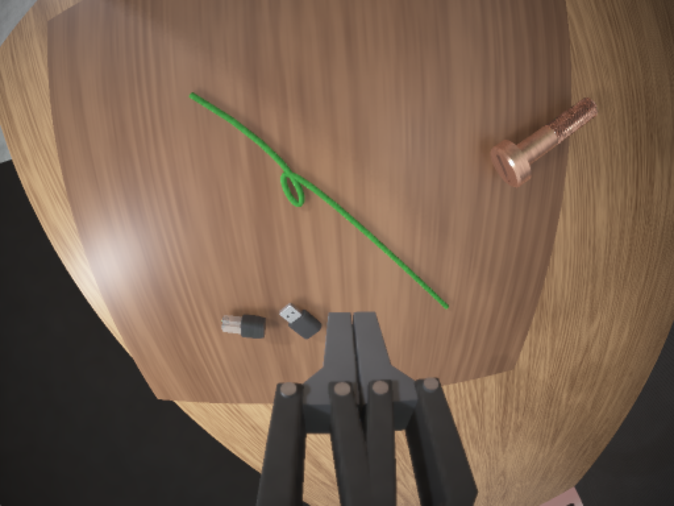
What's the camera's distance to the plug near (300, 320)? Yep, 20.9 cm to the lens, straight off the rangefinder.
From what you told me, 20.9 cm.
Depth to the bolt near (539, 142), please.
That's 15.2 cm.
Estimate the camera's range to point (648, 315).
It's 27.2 cm away.
